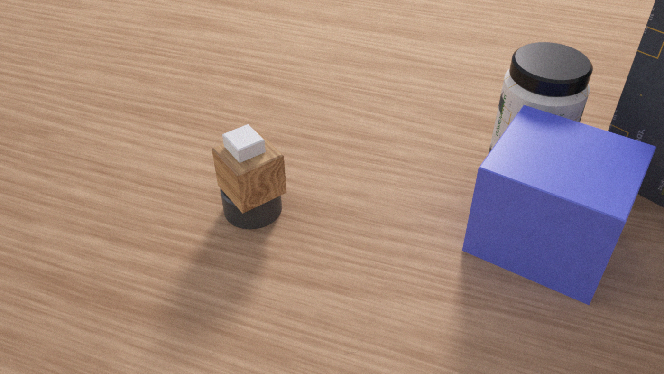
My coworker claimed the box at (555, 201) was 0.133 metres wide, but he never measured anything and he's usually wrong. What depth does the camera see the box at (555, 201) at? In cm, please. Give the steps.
Real span ~ 9.4 cm
Edge pixels: (480, 165), (623, 226)
Apparent span = sqrt((623 - 480)**2 + (226 - 165)**2) = 155 px
Focal length ~ 620 px
Distance = focal length * real span / apparent span = 620 * 9.4 / 155 = 37.6 cm
